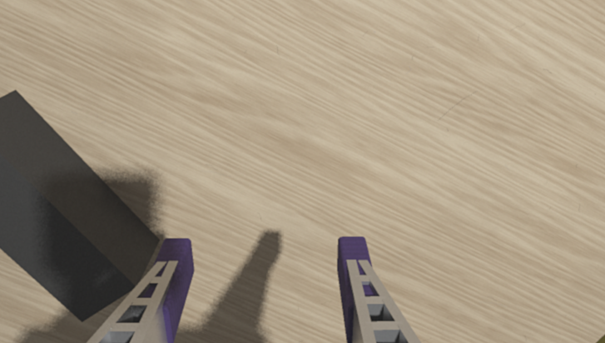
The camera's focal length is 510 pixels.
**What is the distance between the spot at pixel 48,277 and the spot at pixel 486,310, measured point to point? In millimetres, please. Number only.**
239

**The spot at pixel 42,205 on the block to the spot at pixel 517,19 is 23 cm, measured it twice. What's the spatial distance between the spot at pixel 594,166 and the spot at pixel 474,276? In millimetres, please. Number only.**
85

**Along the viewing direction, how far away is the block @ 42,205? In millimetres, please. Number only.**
225

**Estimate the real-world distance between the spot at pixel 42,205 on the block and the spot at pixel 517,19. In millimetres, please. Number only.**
230

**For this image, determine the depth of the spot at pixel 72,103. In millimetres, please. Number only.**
250

